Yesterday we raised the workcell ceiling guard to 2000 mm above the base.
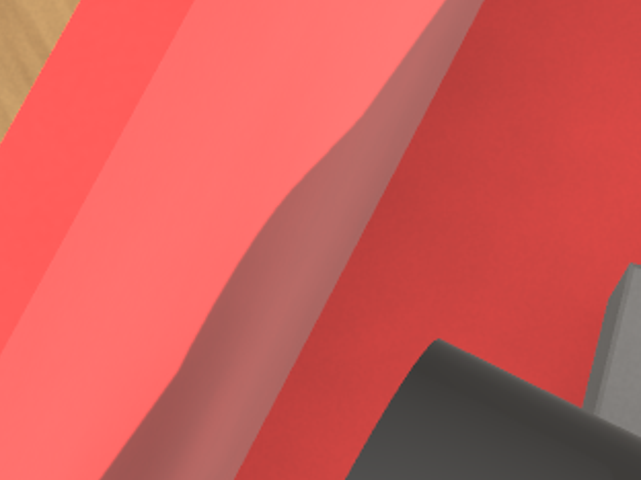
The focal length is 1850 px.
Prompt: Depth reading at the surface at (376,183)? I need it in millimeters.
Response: 301

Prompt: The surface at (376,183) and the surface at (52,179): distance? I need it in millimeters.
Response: 159

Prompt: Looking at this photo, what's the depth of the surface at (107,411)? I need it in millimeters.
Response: 188

